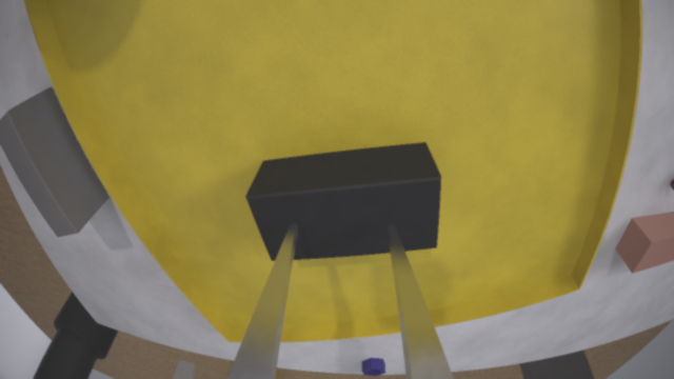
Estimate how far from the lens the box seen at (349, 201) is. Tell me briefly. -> About 10.6 cm from the camera.
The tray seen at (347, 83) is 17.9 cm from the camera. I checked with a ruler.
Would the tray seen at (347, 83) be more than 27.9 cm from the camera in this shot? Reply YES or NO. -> NO
